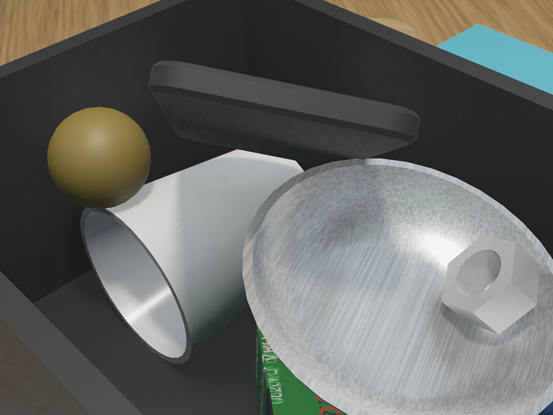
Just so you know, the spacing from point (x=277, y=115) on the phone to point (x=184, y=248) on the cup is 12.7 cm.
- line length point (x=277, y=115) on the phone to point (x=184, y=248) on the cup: 12.7 cm
